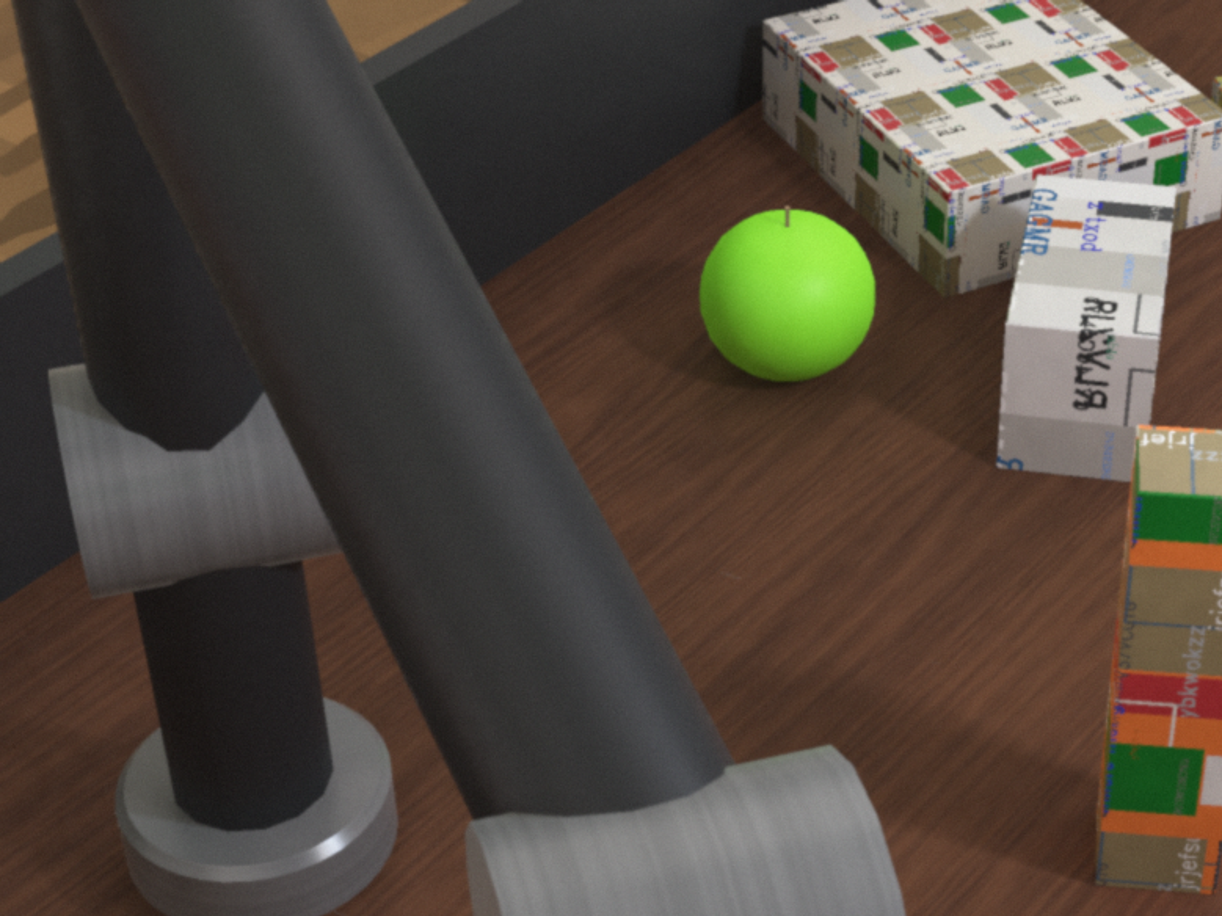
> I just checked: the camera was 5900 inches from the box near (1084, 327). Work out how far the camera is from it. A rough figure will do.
About 44 inches, going by the photo. Is 5900 inches a typo?
